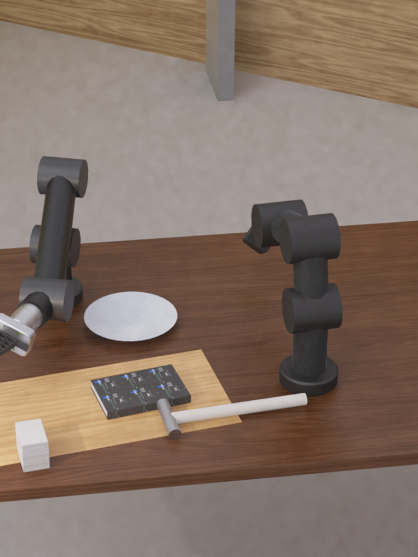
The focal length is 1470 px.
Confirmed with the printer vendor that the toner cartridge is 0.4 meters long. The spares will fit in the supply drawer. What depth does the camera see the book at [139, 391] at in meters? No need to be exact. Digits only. 3.1
